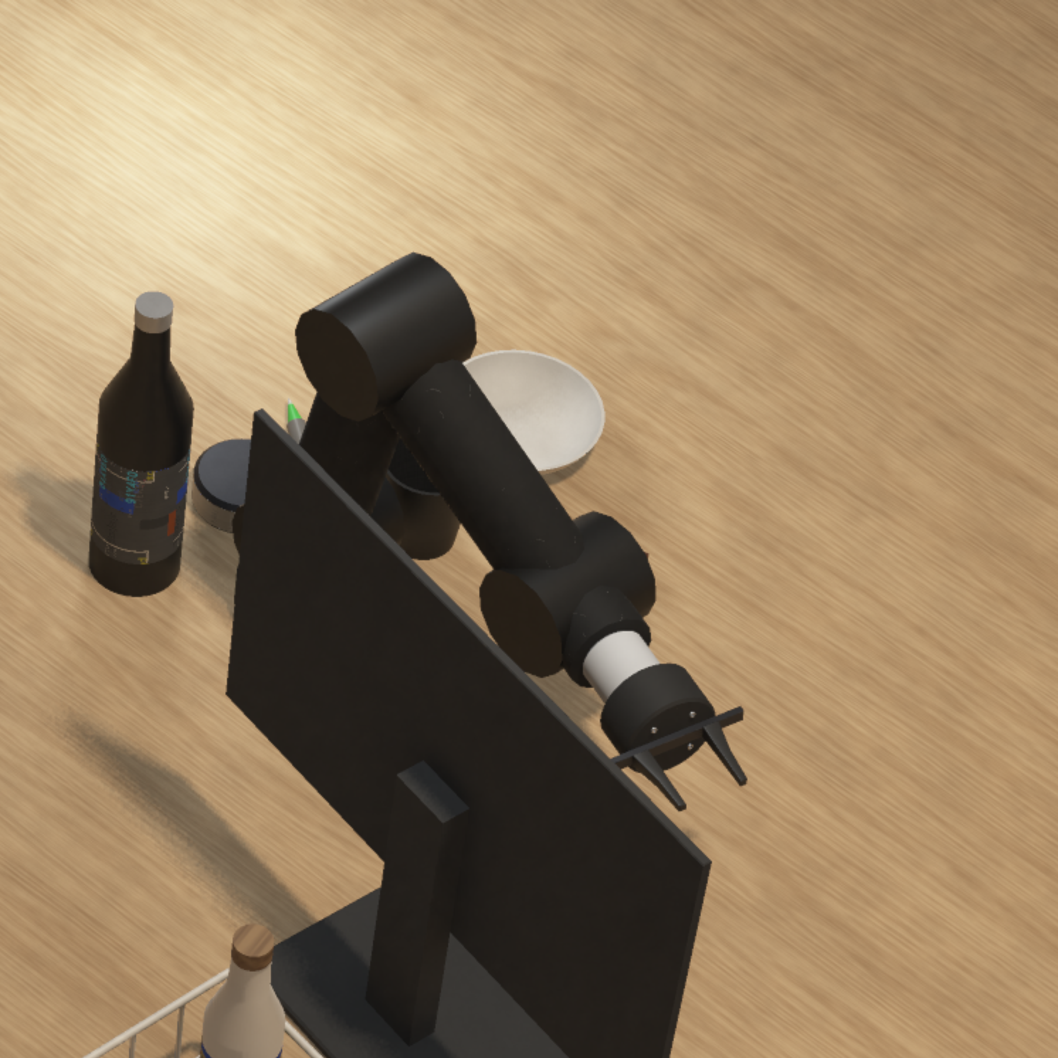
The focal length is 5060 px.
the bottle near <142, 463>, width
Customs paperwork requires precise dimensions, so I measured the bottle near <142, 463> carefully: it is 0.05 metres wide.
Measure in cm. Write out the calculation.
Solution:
Physical span = 5.0 cm, as given
There's nothing to calculate: the width is 5.0 cm.
